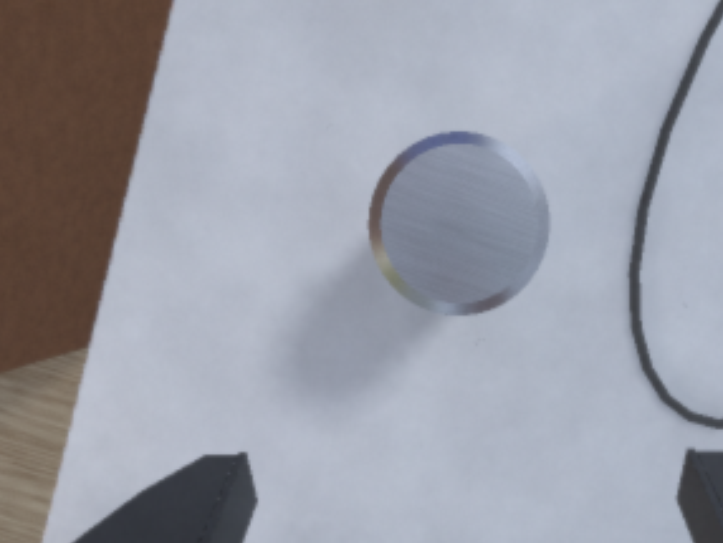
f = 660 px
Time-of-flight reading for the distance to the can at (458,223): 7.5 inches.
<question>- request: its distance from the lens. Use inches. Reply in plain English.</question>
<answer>The can at (458,223) is at a depth of 7.5 inches.</answer>
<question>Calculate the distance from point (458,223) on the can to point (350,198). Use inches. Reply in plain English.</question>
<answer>The Euclidean distance from point (458,223) on the can to point (350,198) measures 5.7 inches.</answer>
